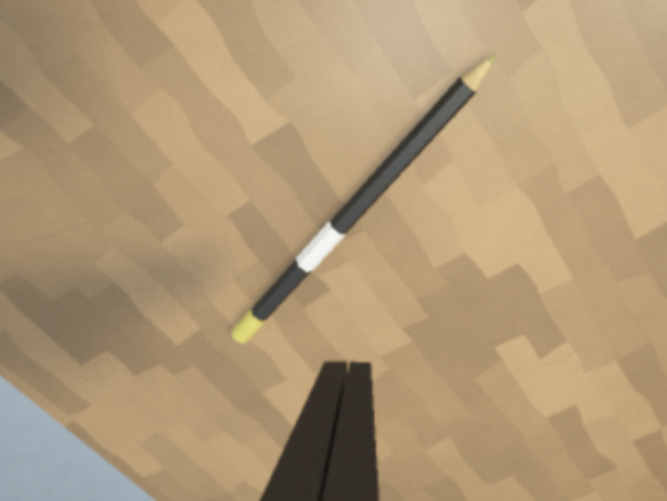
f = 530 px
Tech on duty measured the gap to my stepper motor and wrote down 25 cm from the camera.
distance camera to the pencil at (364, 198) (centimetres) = 17.6
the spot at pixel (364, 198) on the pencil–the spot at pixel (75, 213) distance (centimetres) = 10.3
